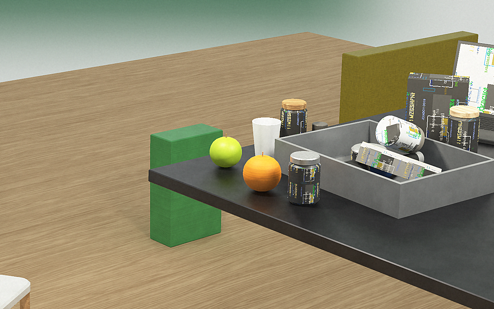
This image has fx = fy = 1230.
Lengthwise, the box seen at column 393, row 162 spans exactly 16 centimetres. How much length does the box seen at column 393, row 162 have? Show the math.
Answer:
Actual size ≈ 16.0 cm (your figure)
No estimate is needed, so the answer is 16.0 cm.
